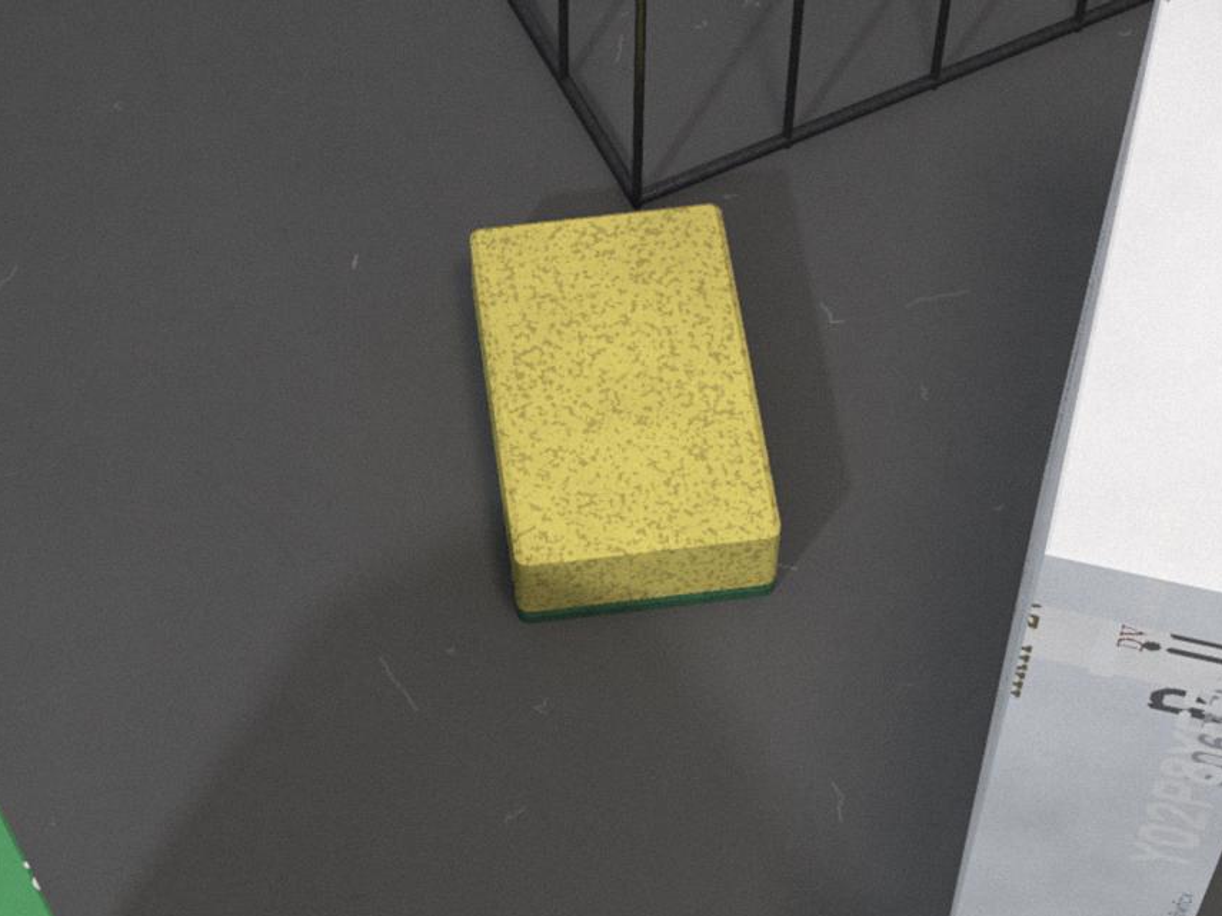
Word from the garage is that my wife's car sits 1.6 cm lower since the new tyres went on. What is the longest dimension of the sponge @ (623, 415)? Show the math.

Depth ≈ 93.6 cm
Opposite edges: (599, 216), (653, 607)
Size in the image = √((653 − 599)² + (607 − 216)²) = 395 px
Focal length ≈ 3270 px
True size = depth × size in the image ÷ focal length = 93.6 × 395 ÷ 3270 = 11.3 cm
